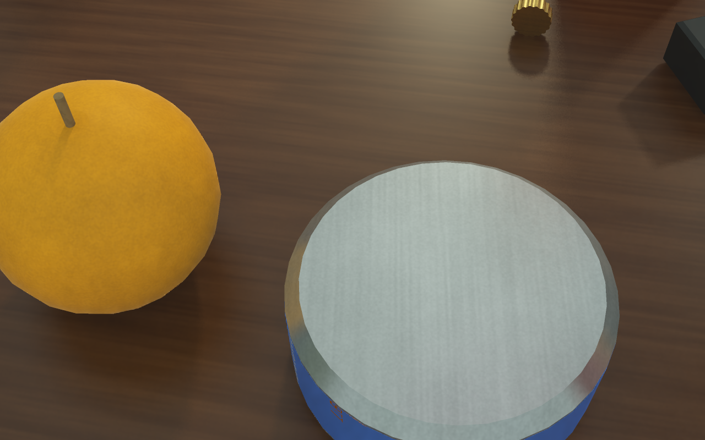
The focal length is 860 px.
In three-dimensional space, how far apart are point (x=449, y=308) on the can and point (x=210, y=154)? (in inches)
Around 3.2in.
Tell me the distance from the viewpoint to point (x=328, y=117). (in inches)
About 11.7in from the camera.
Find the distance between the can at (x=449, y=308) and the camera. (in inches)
The camera is 8.4in from the can at (x=449, y=308).
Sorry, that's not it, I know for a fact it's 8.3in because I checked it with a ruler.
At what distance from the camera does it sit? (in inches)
It's 8.3in, as stated.
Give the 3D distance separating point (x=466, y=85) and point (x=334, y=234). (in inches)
It comes to 4.1in.
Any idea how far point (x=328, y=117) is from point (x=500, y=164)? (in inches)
Straight line: 2.4in.
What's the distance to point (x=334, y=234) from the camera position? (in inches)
8.8in.
